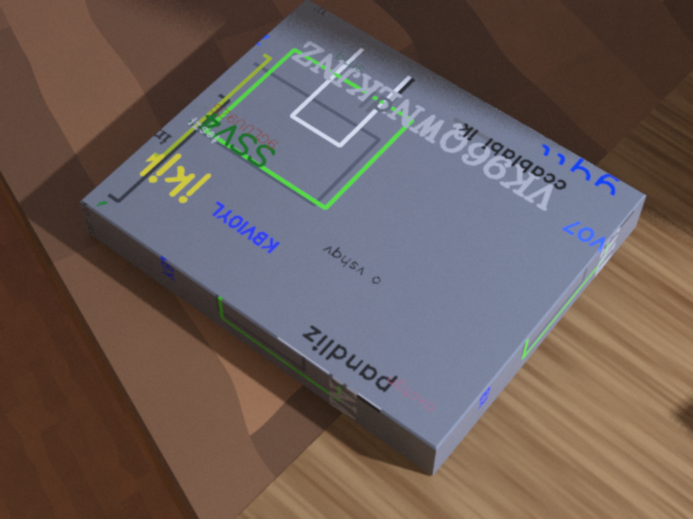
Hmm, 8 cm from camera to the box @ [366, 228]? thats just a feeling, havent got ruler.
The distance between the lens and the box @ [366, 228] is 54 cm.
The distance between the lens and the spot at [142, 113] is 61 cm.
